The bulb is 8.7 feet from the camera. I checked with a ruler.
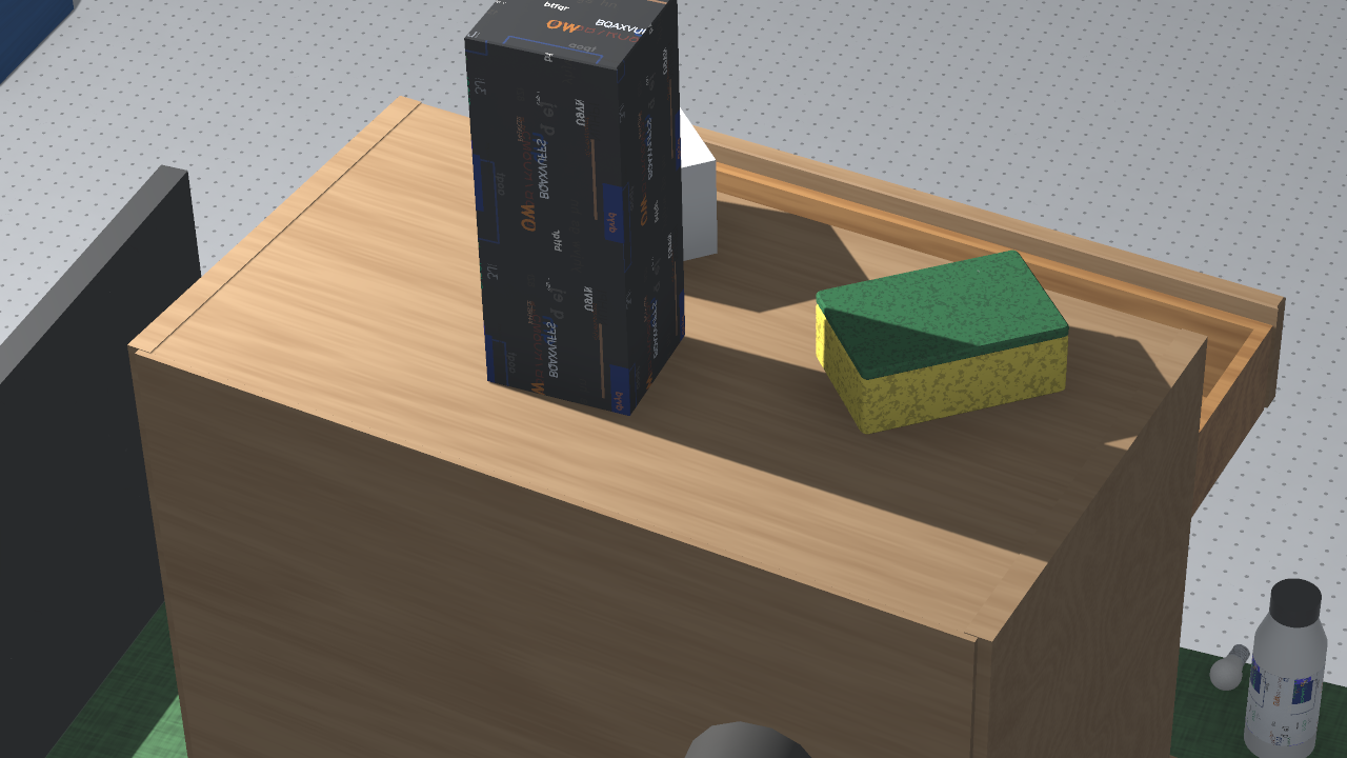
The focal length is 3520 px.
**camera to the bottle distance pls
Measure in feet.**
8.4

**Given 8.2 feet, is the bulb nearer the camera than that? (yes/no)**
No.

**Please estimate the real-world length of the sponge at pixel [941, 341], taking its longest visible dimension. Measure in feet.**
0.5

